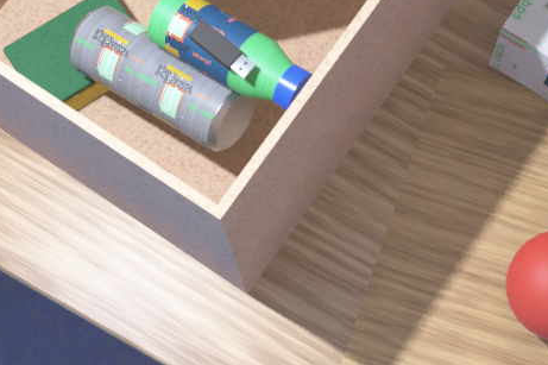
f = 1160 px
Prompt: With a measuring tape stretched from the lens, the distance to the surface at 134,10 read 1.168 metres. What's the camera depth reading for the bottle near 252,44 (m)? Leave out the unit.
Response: 0.968

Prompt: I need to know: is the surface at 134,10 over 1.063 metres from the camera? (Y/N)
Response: Y

